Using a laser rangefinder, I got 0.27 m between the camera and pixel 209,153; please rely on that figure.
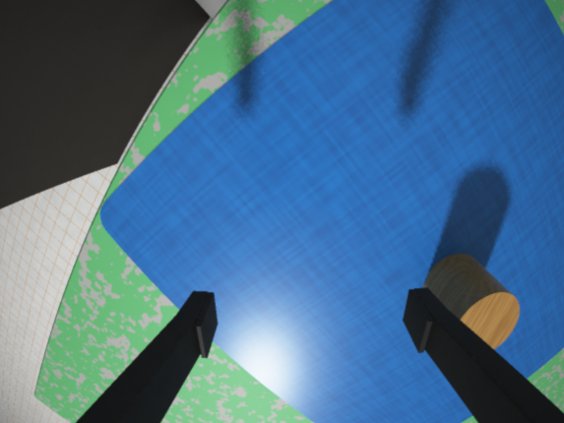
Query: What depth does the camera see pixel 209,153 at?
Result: 0.27 m
